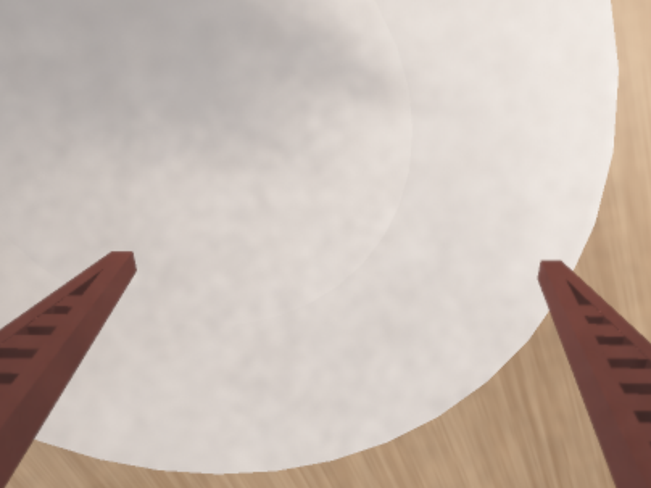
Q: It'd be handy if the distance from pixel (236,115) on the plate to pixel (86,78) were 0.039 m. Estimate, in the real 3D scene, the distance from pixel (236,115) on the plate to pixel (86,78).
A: 0.047 m
